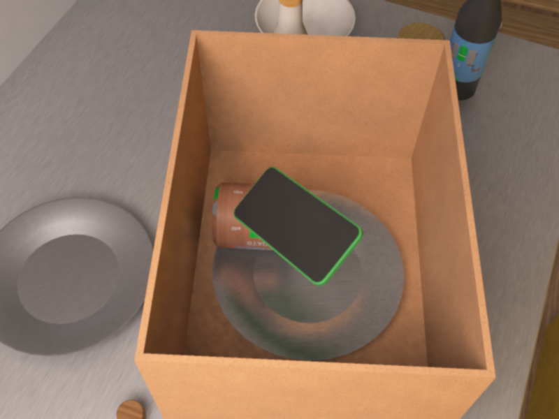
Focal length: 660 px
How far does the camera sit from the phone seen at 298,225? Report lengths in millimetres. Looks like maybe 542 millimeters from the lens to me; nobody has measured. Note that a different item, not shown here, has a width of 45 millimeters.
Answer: It's 718 millimeters away.
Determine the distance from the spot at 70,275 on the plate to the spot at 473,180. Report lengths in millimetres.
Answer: It comes to 558 millimeters.
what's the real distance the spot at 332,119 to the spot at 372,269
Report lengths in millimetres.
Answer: Straight line: 207 millimeters.
